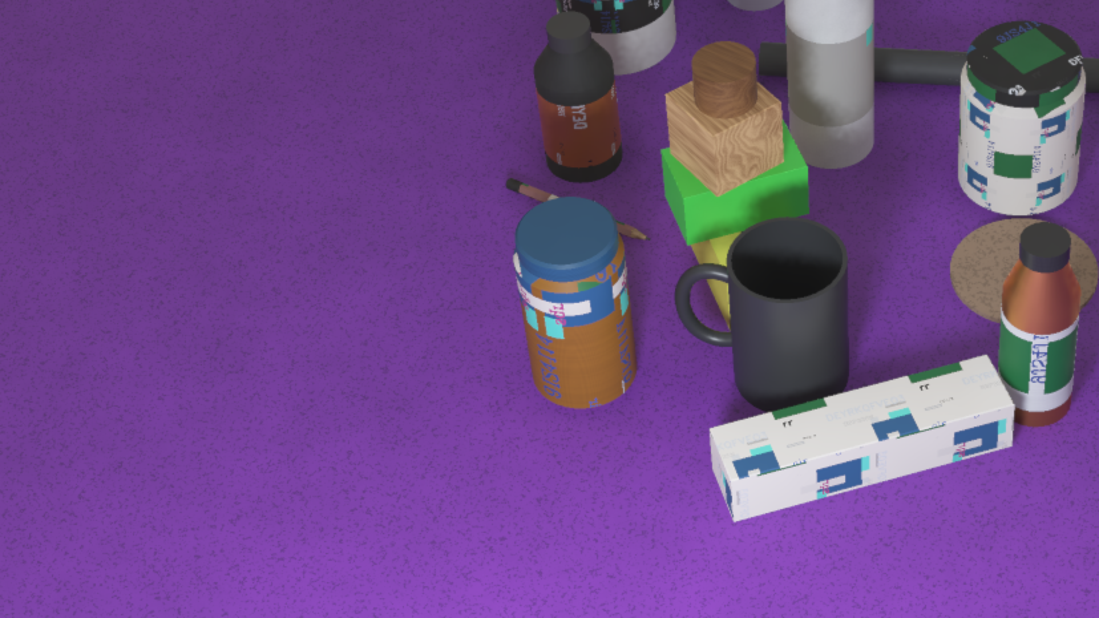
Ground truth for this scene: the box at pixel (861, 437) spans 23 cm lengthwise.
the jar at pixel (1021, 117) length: 16 cm.
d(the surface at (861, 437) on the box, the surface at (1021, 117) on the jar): 32 cm.
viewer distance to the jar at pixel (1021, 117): 184 cm.
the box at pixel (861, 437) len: 23 cm.
